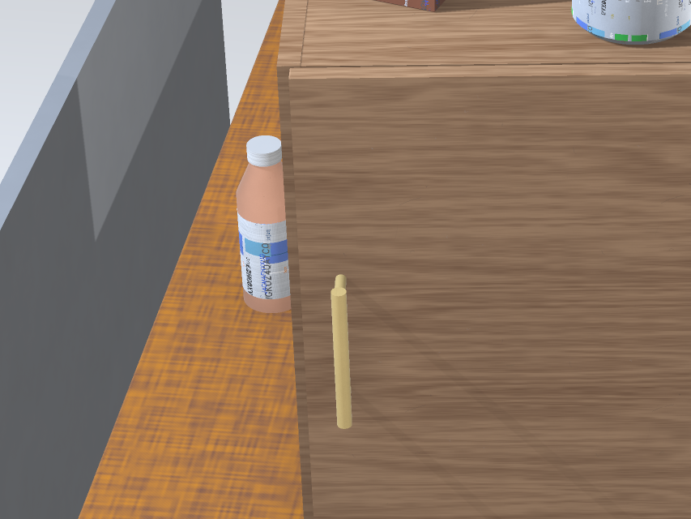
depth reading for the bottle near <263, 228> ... 2.1 m
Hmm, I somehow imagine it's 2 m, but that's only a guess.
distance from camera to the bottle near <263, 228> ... 2.1 m
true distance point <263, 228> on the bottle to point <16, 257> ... 0.2 m
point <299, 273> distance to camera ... 1.7 m
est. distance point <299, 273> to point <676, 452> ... 0.3 m
